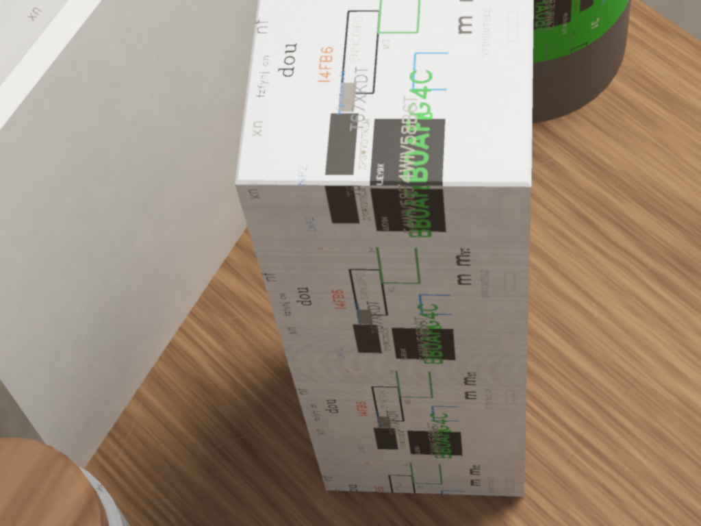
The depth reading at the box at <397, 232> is 365mm.
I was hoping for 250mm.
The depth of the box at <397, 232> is 365mm.
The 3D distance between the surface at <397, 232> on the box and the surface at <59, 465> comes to 121mm.
